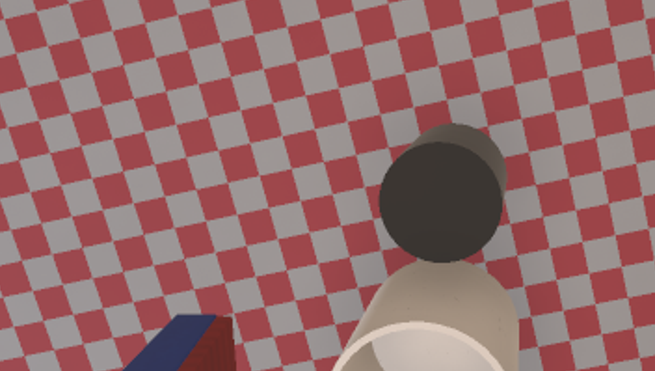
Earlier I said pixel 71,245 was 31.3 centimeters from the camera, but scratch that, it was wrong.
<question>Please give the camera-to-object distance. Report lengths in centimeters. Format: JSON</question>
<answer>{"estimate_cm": 43.8}</answer>
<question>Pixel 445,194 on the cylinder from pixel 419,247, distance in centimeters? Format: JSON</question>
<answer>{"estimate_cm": 2.5}</answer>
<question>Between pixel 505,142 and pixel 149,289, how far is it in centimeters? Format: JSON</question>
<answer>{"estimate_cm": 19.2}</answer>
